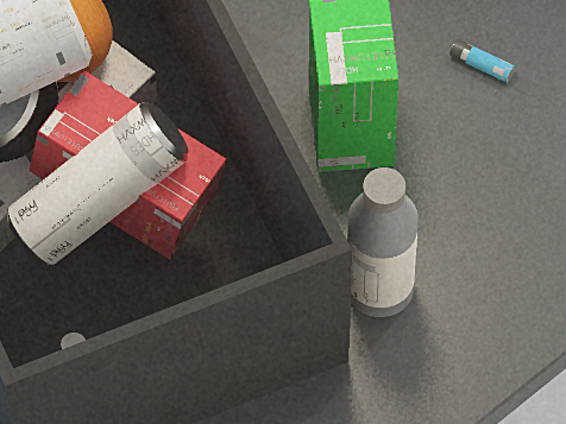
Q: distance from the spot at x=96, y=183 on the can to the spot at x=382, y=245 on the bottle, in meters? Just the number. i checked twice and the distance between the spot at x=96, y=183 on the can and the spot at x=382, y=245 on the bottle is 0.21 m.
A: 0.21
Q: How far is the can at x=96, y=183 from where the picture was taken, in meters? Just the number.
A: 2.43
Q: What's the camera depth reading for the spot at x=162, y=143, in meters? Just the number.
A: 2.42
